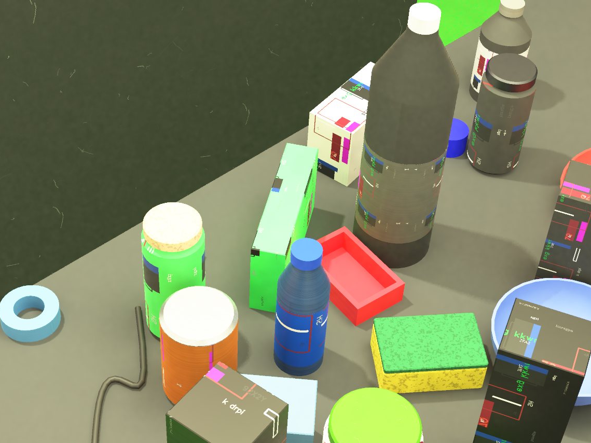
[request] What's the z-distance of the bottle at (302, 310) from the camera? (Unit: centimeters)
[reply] Roughly 110.7cm from the viewpoint.
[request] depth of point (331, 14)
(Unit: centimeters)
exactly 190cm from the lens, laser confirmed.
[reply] The depth is 190cm.
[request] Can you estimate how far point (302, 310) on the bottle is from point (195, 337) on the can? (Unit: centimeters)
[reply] Straight line: 10.8cm.
